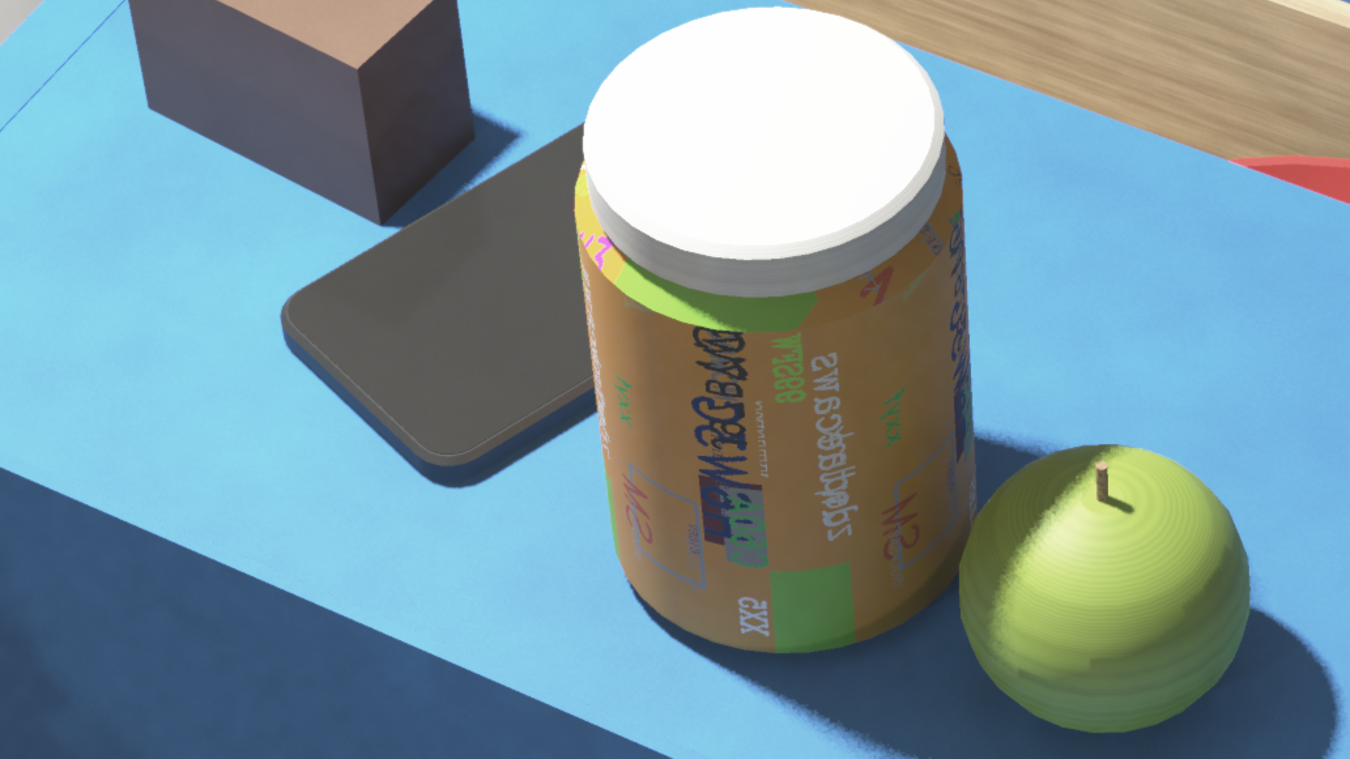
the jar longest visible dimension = 143 millimeters
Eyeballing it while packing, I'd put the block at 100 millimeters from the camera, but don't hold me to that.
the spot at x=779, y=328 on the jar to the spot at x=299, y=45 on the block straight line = 199 millimeters
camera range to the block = 1302 millimeters
